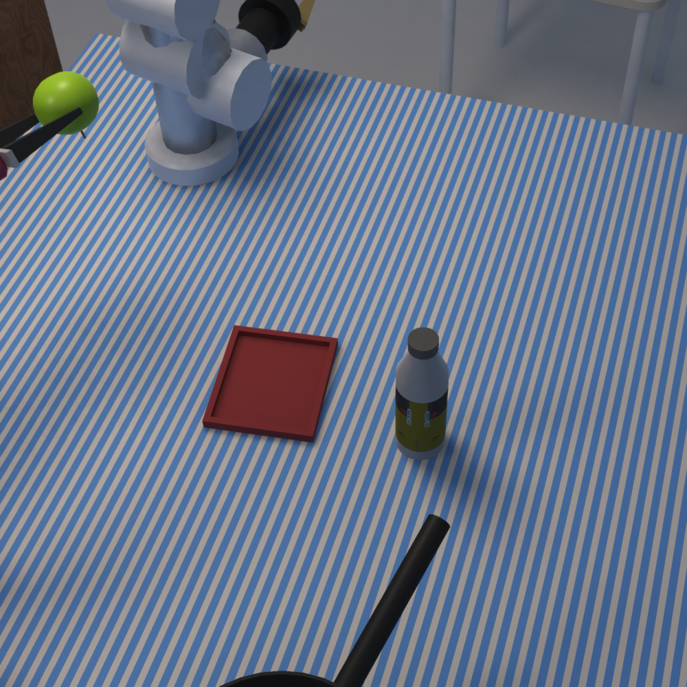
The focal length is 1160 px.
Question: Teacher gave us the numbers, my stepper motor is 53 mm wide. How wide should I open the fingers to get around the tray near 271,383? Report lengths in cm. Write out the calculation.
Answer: Depth ~ 127.4 cm
Edges: (217, 375), (325, 390)
Size in pixels = sqrt((325 - 217)**2 + (390 - 375)**2) = 109 px
Real size = depth * size in pixels / focal length = 127.4 * 109 / 1160 = 12.0 cm
